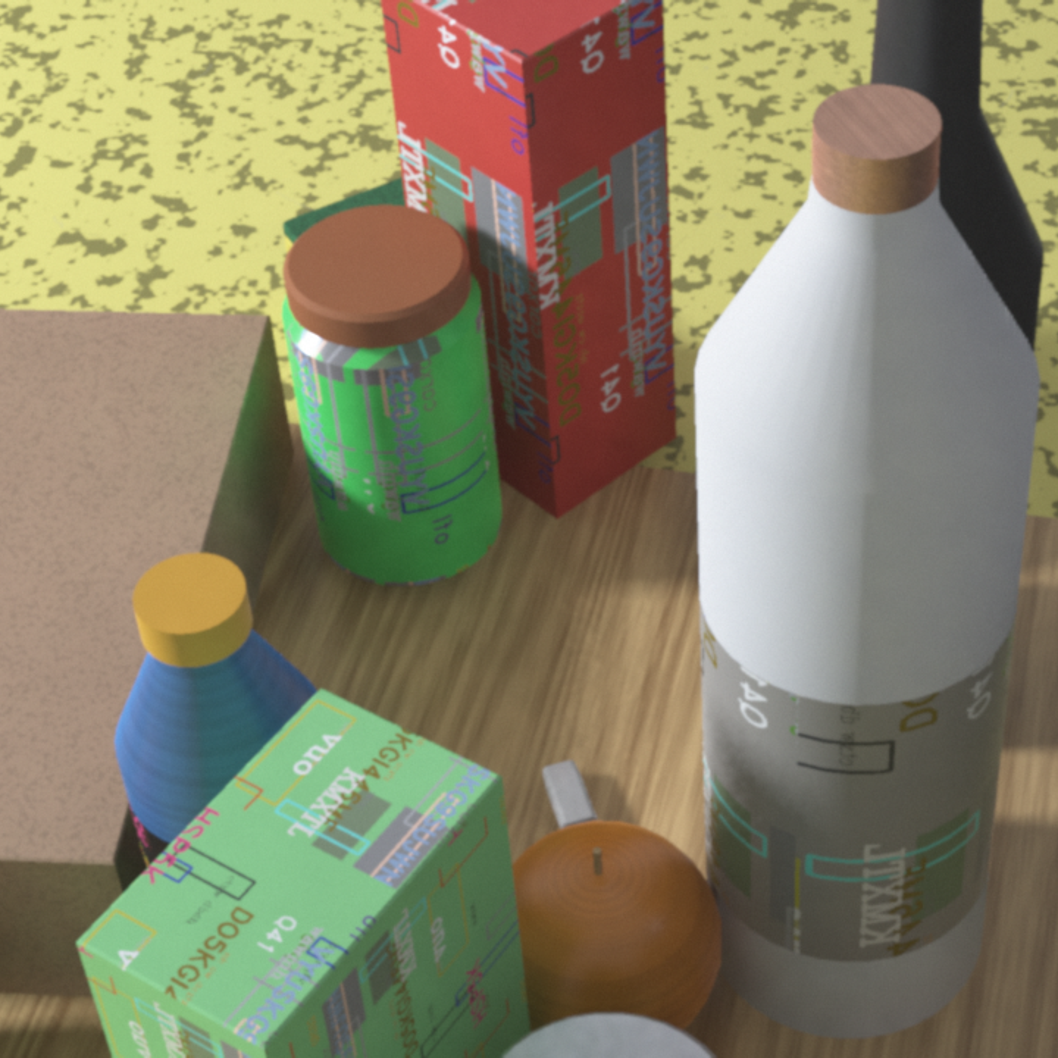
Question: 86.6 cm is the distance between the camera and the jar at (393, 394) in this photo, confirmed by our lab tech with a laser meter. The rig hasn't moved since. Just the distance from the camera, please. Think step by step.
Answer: Depth: about 86.6 cm (your figure)
Answer: 86.6 cm
